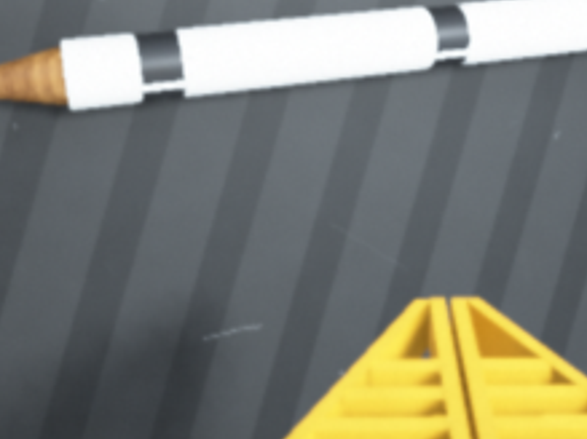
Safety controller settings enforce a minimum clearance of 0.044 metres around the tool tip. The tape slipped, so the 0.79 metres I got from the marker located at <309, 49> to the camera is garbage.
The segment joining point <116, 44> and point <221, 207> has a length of 0.039 metres.
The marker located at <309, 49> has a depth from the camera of 0.153 metres.
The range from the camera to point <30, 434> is 0.167 metres.
